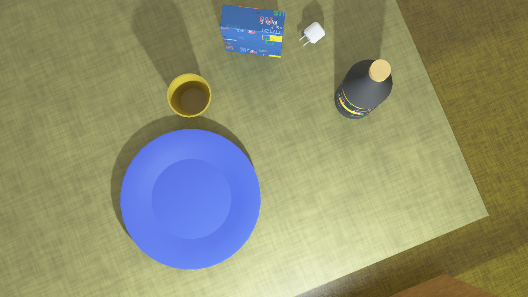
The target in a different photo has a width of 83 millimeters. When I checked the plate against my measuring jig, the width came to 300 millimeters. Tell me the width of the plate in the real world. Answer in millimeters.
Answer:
300 mm
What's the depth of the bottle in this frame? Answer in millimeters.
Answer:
approximately 1267 mm
